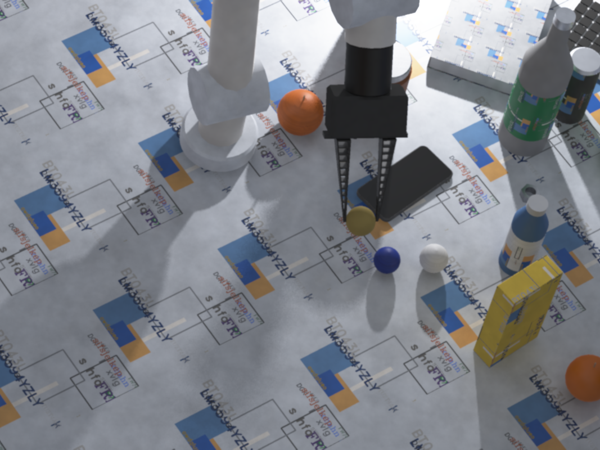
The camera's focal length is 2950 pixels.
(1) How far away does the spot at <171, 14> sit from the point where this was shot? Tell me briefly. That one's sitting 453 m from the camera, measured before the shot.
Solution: 453 m can't be right. It looks like about 453 cm.
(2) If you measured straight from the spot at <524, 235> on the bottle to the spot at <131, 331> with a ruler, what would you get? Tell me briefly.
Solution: Roughly 59 cm.
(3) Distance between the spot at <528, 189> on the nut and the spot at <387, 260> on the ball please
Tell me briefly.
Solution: roughly 28 cm
